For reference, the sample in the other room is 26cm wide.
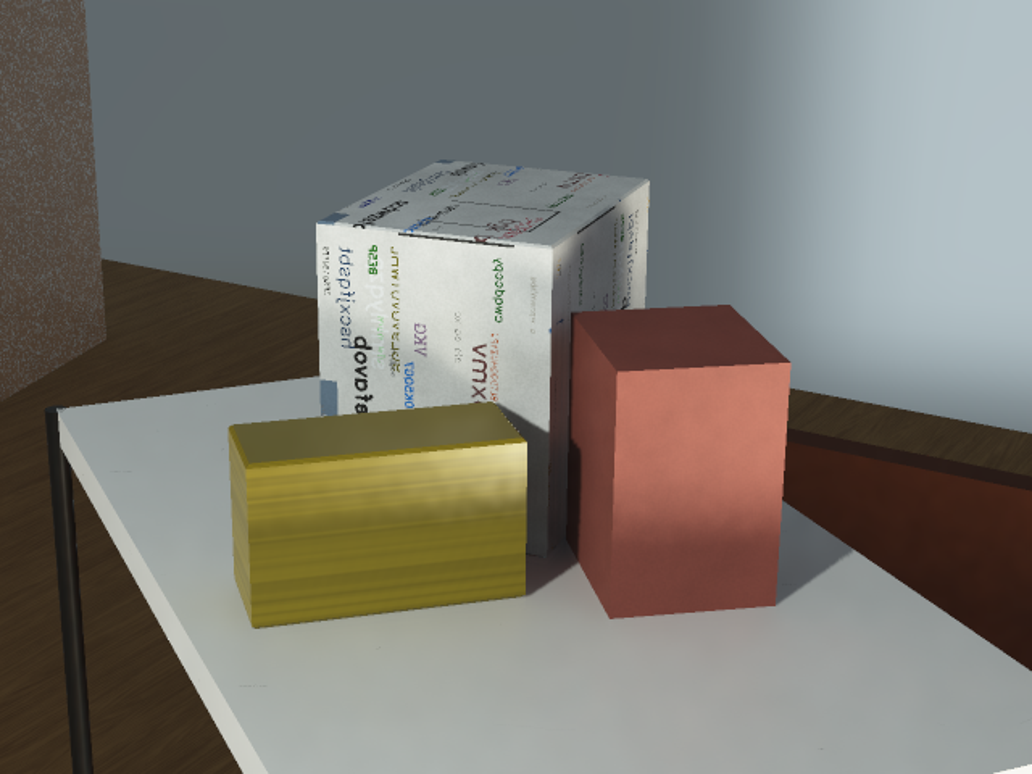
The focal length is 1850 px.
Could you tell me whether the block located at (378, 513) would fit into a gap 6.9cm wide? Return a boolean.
true
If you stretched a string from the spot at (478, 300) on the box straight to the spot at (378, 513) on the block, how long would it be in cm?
7.3
